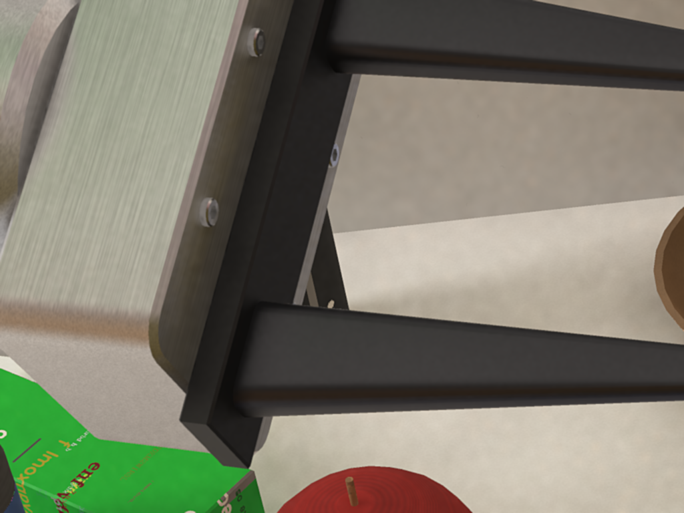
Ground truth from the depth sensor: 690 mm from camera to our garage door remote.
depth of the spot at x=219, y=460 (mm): 436
